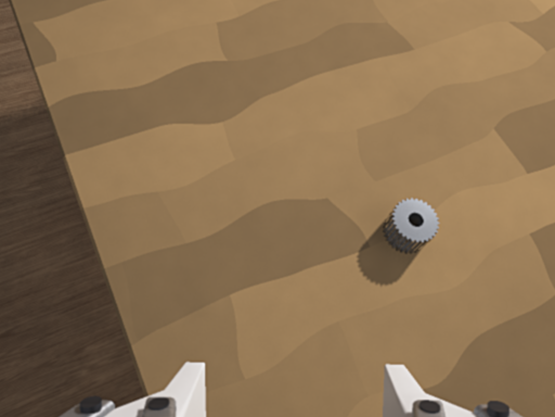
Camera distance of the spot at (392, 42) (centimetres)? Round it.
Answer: 36
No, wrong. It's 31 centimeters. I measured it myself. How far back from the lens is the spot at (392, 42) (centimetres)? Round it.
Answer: 31
